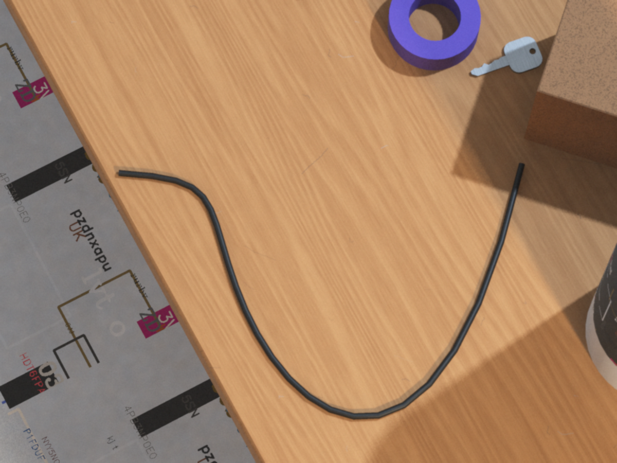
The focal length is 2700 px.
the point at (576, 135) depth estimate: 1.62 meters
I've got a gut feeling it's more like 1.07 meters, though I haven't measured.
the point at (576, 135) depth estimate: 1.62 meters
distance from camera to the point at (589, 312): 1.6 meters
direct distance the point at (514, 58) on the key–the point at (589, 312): 0.17 meters
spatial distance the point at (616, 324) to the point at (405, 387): 0.15 meters
